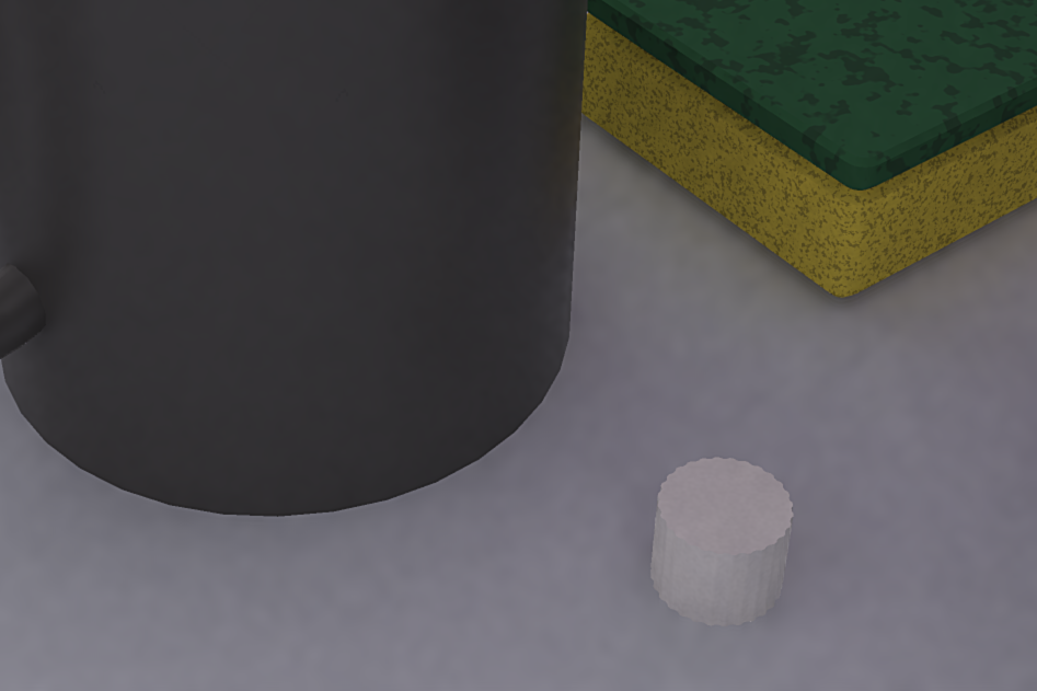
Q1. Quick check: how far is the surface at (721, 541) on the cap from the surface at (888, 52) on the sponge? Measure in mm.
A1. 99 millimetres

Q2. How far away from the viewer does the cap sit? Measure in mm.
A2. 254 millimetres

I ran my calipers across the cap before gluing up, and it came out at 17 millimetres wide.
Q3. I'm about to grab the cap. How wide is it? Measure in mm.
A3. 17 millimetres

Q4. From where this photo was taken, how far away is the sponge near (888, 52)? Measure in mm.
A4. 317 millimetres

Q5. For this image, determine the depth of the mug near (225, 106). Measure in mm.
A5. 233 millimetres

